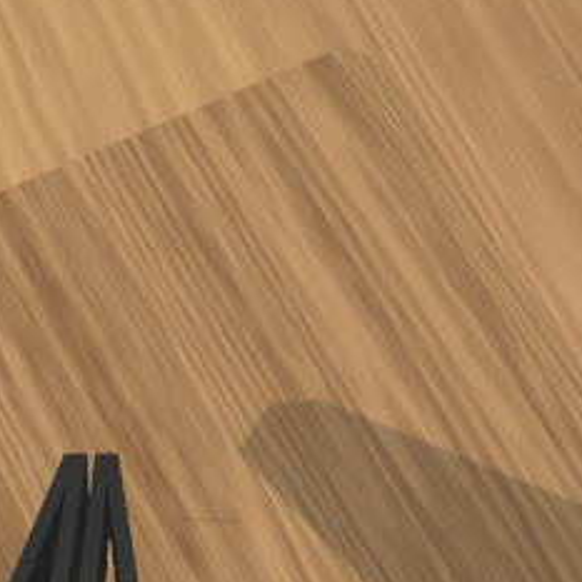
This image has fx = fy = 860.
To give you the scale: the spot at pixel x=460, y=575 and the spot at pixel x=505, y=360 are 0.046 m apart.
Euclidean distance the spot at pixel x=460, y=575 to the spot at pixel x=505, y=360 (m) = 0.046
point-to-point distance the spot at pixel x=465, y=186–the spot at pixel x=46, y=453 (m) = 0.114
